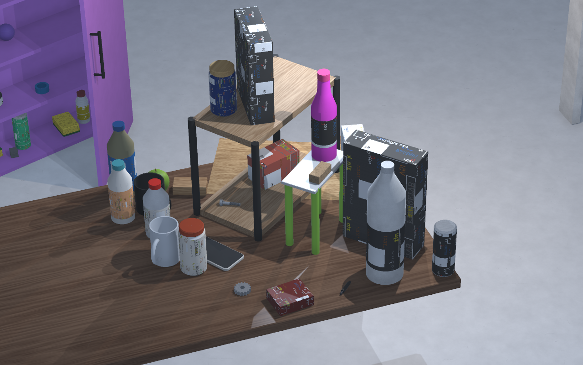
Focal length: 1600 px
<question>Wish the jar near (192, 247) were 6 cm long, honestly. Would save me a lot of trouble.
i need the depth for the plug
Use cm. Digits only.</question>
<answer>371</answer>
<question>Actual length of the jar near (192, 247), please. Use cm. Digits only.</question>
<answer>14</answer>
